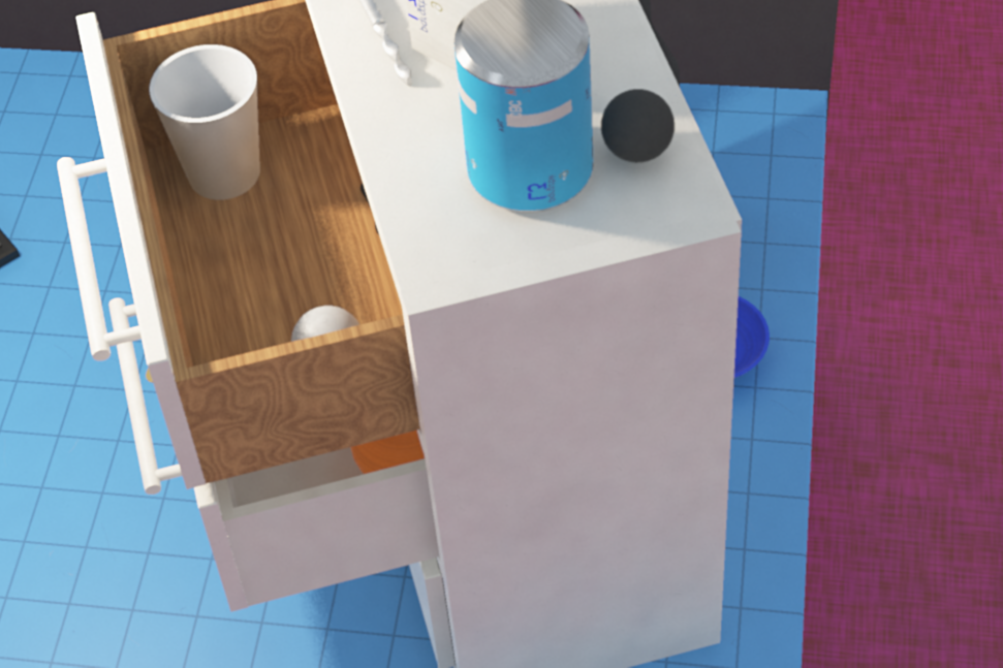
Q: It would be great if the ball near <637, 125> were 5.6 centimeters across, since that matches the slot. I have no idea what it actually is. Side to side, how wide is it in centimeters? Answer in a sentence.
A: For the ball near <637, 125>, the width is 4.1 centimeters.
